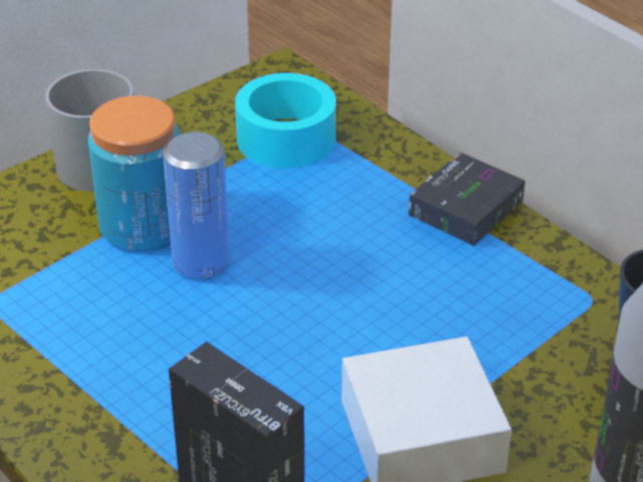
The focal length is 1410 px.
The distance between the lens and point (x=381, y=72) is 327 cm.
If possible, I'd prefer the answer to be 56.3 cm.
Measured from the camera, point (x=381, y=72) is 327 cm away.
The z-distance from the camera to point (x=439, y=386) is 112 cm.
